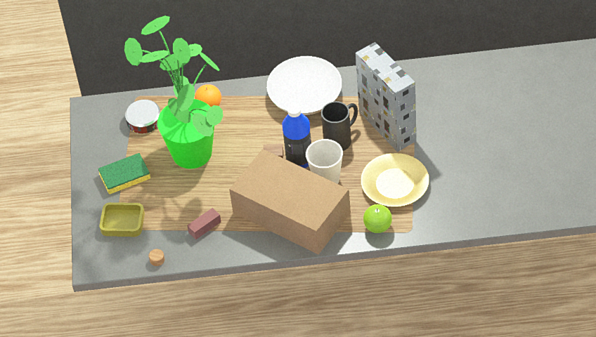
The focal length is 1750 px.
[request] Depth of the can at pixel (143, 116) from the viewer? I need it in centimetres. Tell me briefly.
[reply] 417 centimetres from the camera.
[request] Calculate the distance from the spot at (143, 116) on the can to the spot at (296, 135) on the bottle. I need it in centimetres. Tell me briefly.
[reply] Looks like 41 centimetres.
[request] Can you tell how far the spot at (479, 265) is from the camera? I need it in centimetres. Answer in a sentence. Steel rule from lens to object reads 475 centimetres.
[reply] It's 475 centimetres away.
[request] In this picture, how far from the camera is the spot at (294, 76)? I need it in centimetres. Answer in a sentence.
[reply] The depth is 425 centimetres.
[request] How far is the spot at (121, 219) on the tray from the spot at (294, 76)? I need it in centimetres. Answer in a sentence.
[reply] I get 57 centimetres.
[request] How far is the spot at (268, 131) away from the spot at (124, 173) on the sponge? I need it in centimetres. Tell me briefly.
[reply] 36 centimetres
